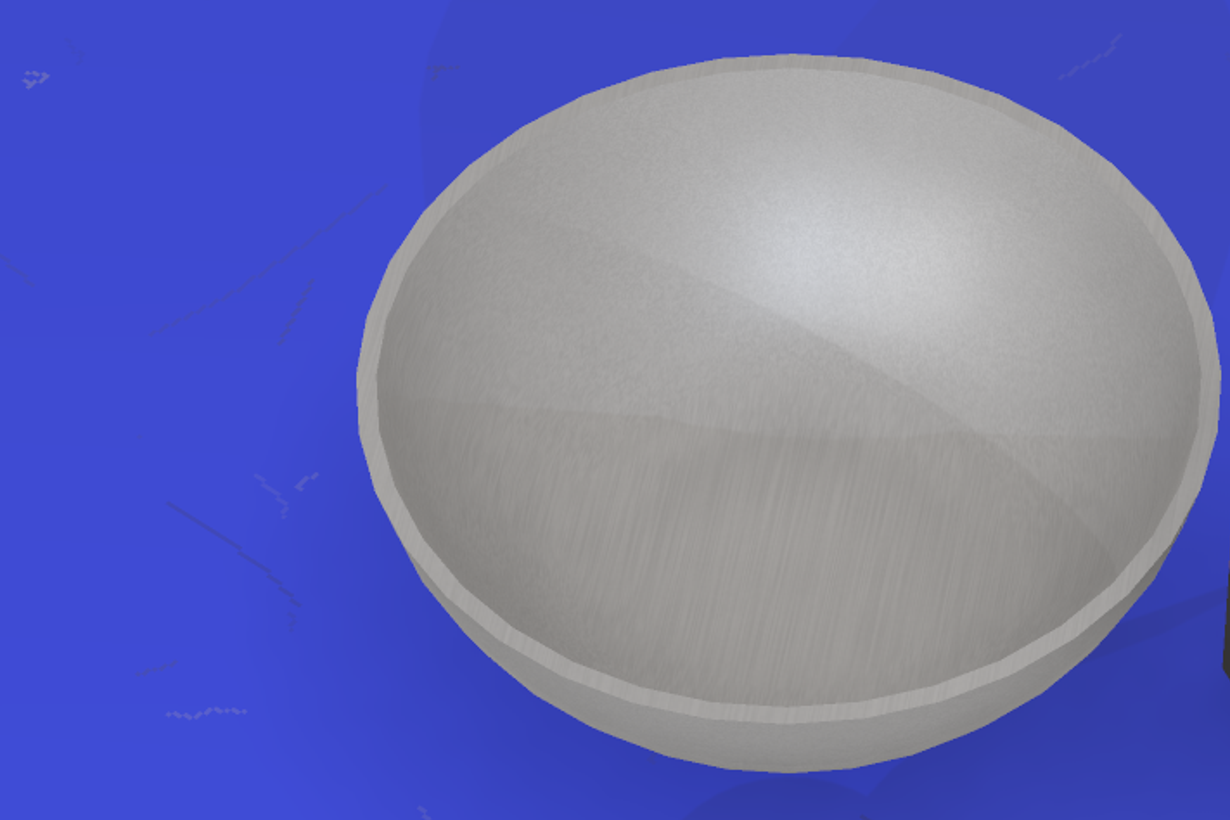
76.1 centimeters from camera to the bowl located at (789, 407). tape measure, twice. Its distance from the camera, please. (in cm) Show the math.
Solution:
Distance = 76.1 cm (from the question)
No estimate is needed, so the answer is 76.1 cm.
